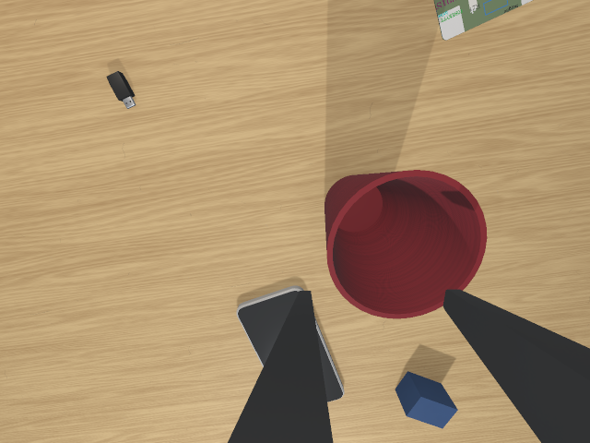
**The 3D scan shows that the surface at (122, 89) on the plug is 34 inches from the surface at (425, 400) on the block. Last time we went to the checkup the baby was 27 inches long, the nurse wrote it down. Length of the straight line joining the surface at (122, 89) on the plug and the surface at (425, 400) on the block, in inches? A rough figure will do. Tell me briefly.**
Straight line: 34 inches.

